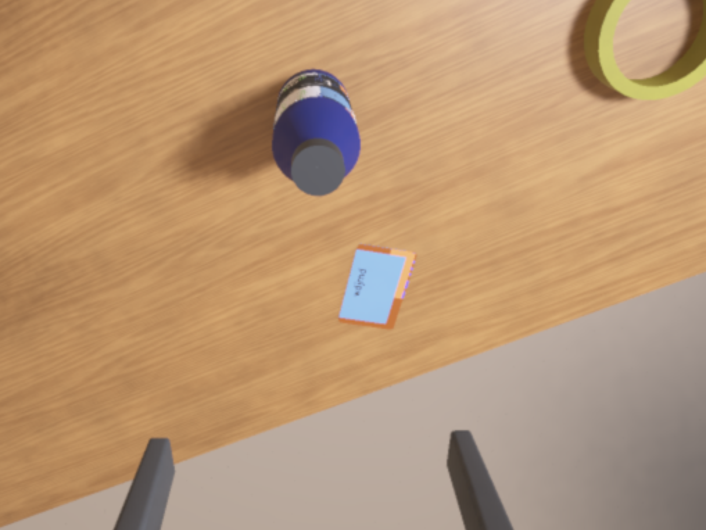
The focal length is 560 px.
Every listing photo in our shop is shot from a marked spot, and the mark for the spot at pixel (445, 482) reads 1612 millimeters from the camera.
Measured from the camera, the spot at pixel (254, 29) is 303 millimeters away.
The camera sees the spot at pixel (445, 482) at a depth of 1612 millimeters.
